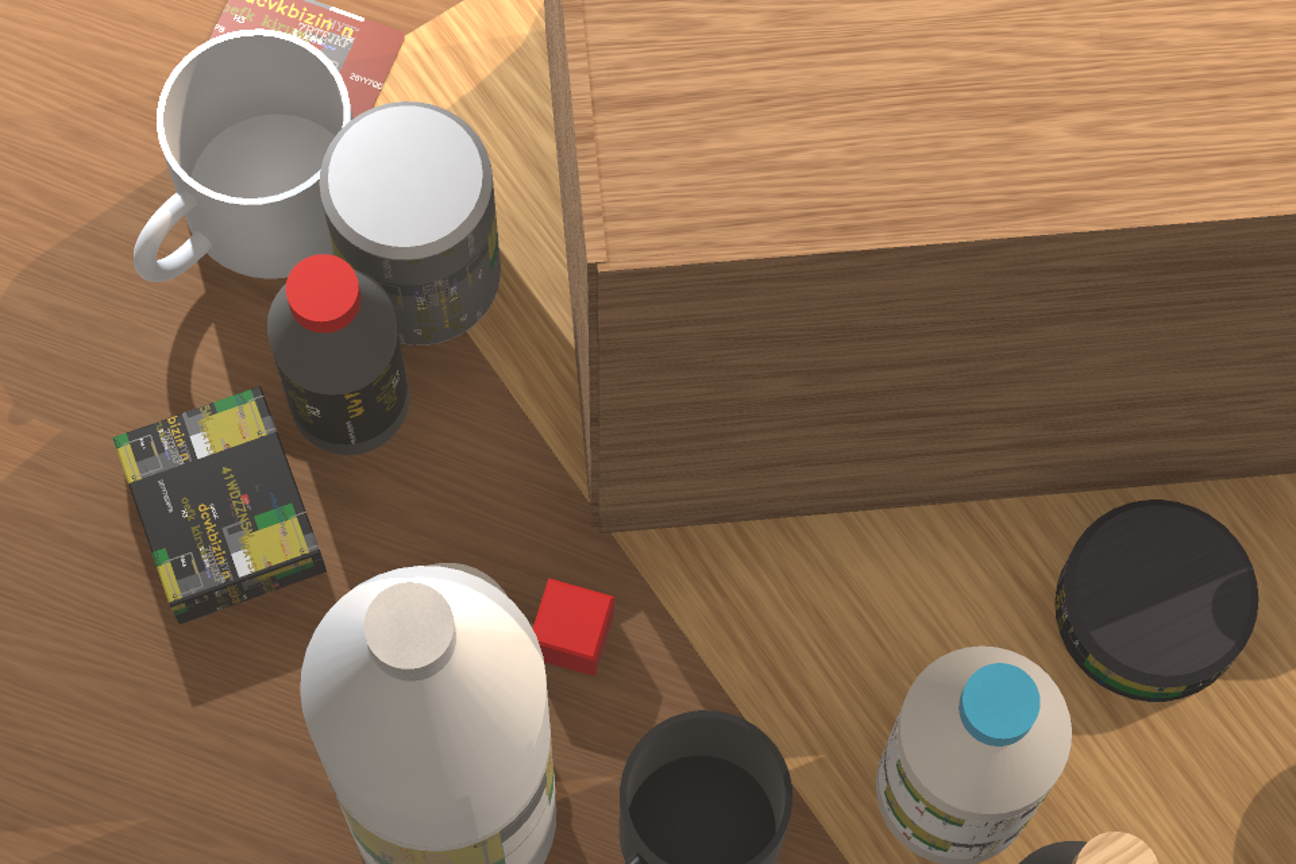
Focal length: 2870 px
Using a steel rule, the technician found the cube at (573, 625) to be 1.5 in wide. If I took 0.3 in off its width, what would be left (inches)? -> 1.2
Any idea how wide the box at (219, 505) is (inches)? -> 3.2
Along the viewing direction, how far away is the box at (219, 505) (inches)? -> 59.6
